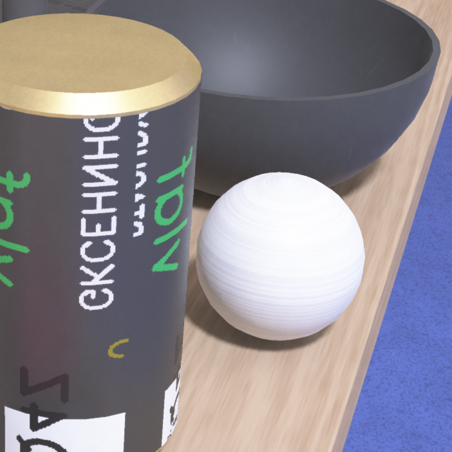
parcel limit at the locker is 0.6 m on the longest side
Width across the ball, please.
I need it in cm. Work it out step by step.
Depth ≈ 43.9 cm
Opposite edges: (196, 256), (364, 256)
Span in the image = 364 − 196 = 168 px
Focal length ≈ 1330 px
Real span = depth × span in the image / focal length = 43.9 × 168 / 1330 = 5.5 cm
